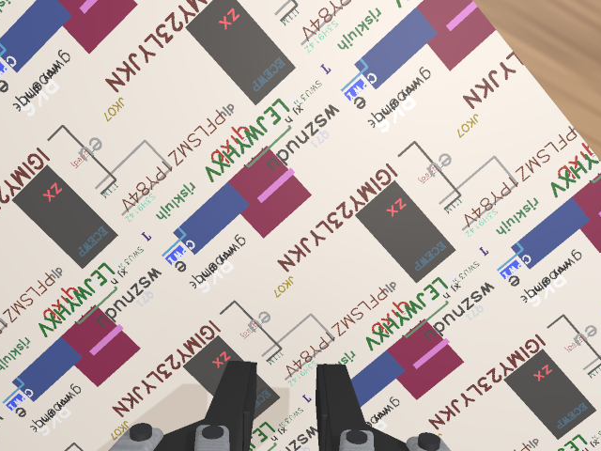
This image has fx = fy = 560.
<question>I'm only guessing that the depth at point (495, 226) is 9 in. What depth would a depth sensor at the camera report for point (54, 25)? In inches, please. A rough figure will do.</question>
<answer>6 in.</answer>
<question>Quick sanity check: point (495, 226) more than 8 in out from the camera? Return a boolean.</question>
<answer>False</answer>
